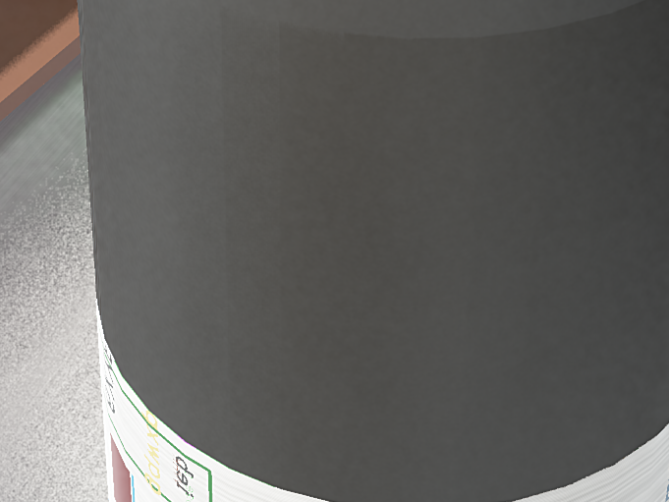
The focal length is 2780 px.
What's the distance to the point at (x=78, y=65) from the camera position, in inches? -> 27
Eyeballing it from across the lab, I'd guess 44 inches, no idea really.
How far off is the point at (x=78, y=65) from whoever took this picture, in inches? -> 27
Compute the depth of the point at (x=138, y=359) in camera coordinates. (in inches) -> 15
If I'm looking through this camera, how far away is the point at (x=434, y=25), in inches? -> 12
